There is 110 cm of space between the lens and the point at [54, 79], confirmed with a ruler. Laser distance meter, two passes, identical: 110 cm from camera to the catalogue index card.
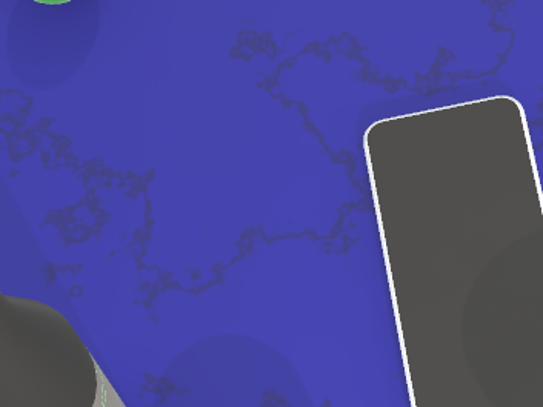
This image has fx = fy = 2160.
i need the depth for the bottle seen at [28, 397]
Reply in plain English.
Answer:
84.8 cm from the camera.
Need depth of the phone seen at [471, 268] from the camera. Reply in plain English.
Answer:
100.8 cm from the camera.
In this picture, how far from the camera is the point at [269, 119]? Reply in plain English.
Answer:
107 cm.
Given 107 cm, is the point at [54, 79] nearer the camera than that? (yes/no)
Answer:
no
